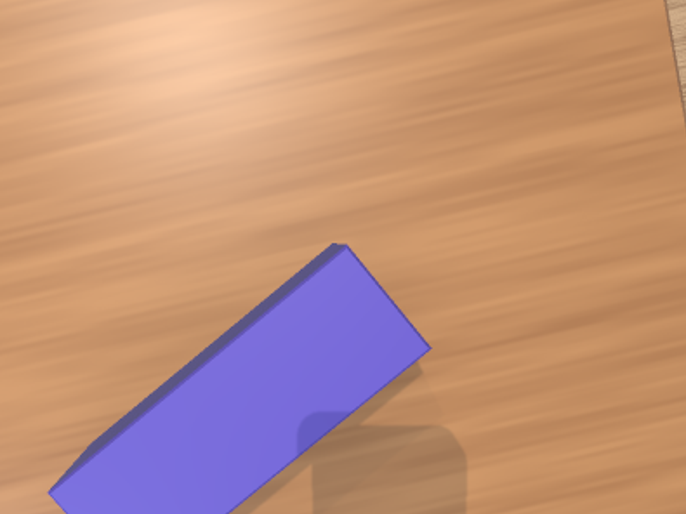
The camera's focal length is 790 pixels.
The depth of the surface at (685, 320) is 25.9 centimetres.
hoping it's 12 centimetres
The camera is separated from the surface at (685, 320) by 25.9 centimetres.
